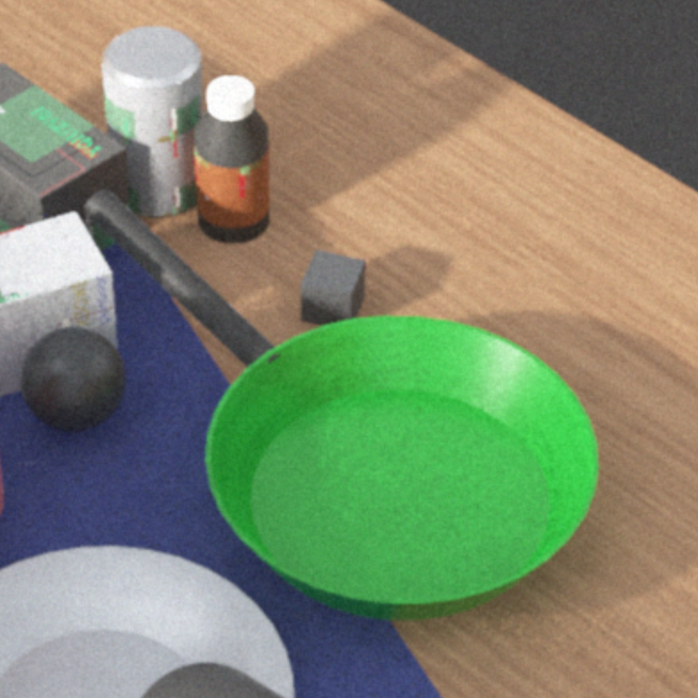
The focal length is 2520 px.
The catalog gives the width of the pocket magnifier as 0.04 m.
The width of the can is 0.06 m.
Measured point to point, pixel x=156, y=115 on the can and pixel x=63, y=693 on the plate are 0.43 m apart.
